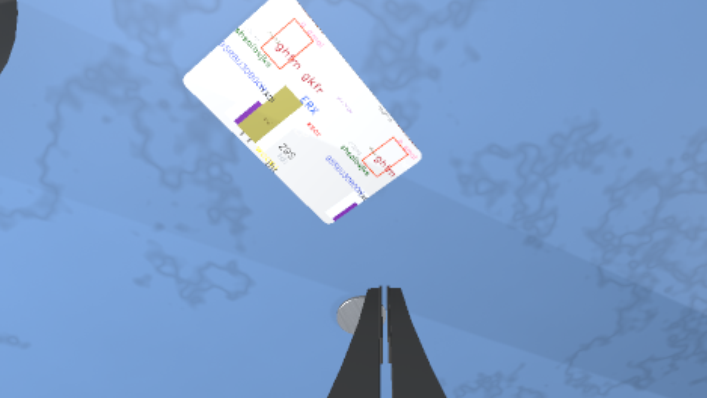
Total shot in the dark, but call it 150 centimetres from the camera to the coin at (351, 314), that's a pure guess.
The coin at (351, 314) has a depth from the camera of 25.5 centimetres.
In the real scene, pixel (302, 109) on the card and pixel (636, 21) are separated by 13.4 centimetres, point to point.
